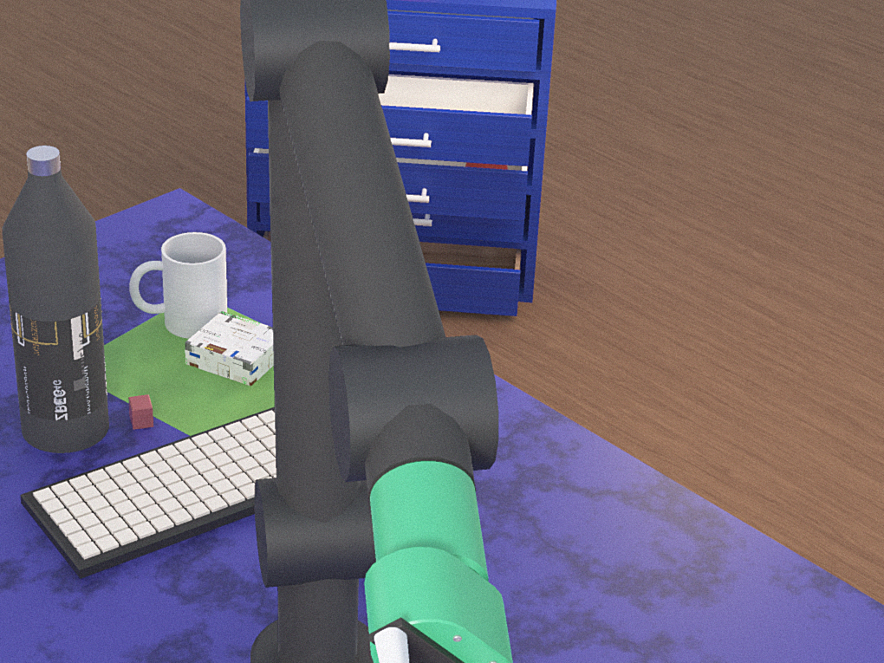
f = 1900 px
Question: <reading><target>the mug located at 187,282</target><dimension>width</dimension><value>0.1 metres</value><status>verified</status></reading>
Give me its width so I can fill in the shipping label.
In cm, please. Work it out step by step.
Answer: Actual size ≈ 10.0 cm (as stated)
There's nothing to calculate: the width is 10.0 cm.
